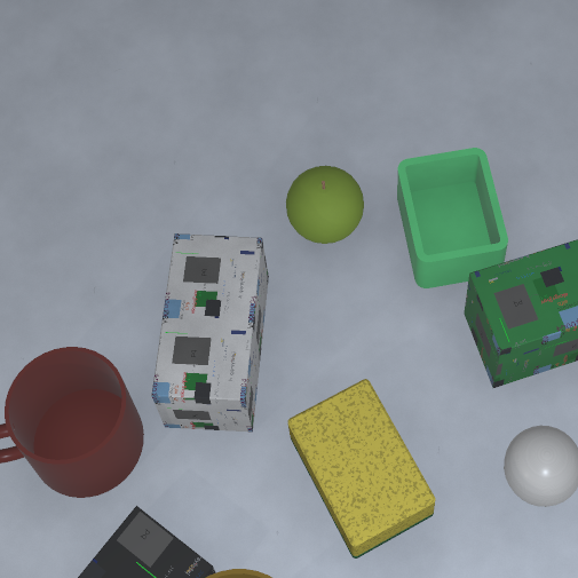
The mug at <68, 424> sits 41.1 in from the camera.
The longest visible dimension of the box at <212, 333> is 5.6 in.
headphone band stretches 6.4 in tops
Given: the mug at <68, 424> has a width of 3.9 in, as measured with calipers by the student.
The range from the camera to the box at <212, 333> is 37.3 in.
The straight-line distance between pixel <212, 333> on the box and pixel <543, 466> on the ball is 9.4 in.
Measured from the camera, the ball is 36.2 in away.
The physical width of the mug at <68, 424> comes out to 3.9 in.
